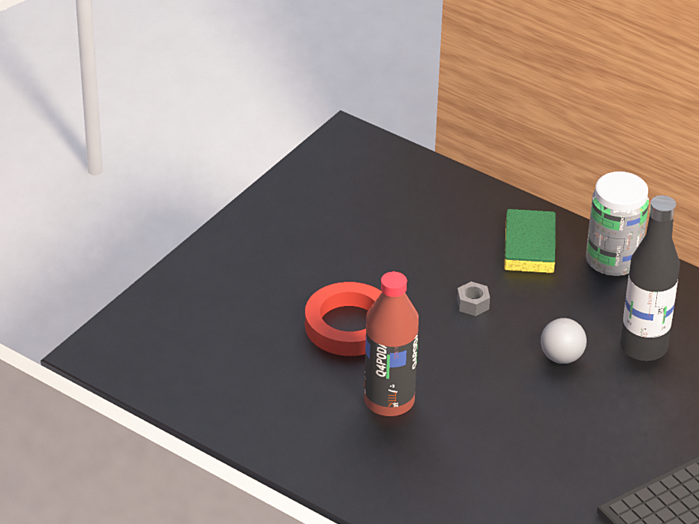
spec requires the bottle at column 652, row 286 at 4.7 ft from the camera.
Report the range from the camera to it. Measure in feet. The bottle at column 652, row 286 has a depth from the camera of 9.3 ft.
